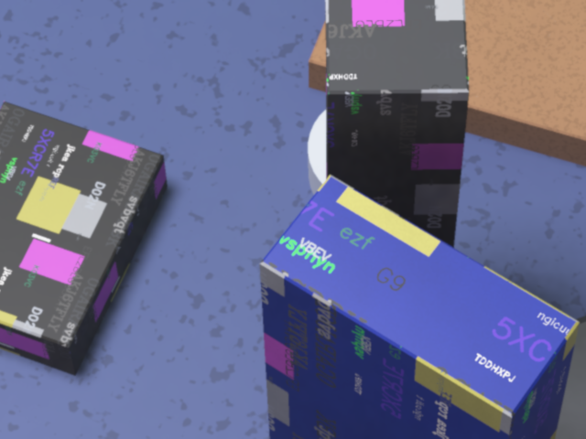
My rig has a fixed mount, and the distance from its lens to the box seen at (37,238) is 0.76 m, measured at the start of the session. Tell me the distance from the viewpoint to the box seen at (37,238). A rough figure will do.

0.76 m

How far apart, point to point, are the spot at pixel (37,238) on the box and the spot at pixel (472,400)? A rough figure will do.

0.21 m

